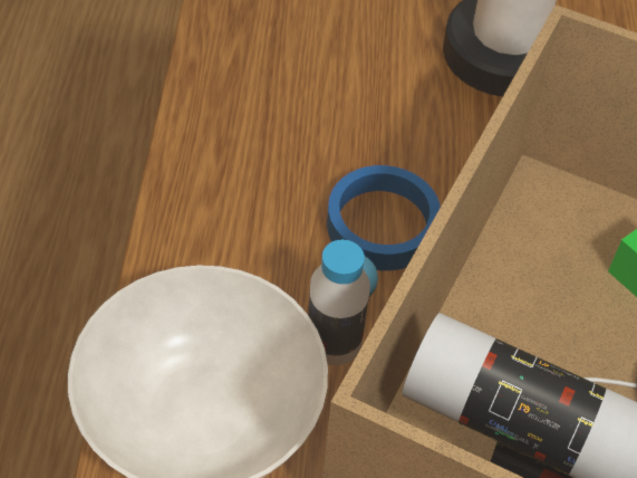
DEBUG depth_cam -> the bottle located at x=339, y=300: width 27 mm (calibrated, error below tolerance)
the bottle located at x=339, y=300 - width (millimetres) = 27
